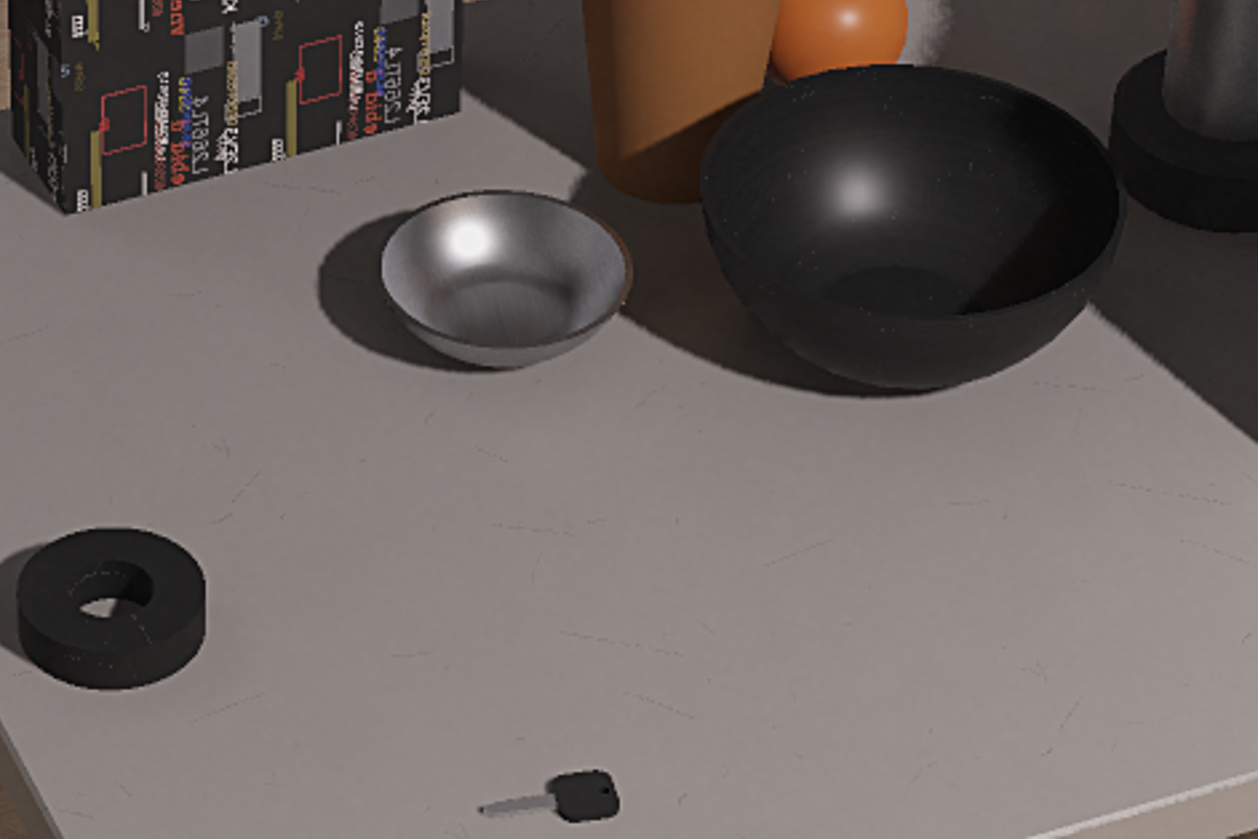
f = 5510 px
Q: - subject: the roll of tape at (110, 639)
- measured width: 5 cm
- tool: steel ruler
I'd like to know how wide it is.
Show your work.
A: Physical span ≈ 5.0 cm, as given
There's nothing to calculate: the width is 5.0 cm.
